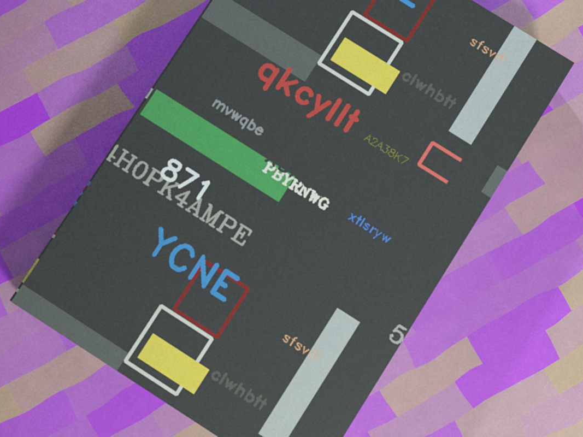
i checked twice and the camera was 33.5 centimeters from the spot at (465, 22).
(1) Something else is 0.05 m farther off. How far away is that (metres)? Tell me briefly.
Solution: It works out to 0.385 m.
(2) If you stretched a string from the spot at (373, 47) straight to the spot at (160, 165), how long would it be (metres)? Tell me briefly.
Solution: Straight line: 0.085 m.
